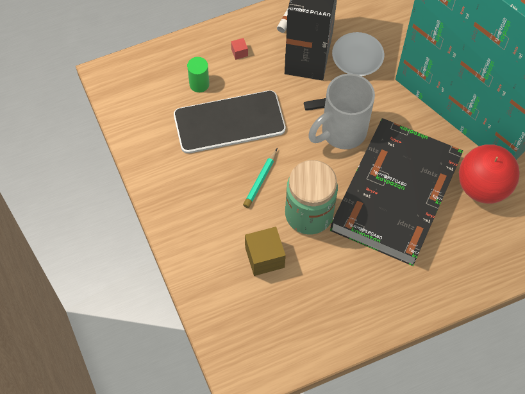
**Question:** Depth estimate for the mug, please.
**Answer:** 1.34 m.

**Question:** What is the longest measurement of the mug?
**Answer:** 0.11 m.

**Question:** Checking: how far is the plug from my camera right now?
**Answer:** 1.42 m.

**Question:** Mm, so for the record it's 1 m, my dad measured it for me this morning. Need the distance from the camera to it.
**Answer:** 1 m.

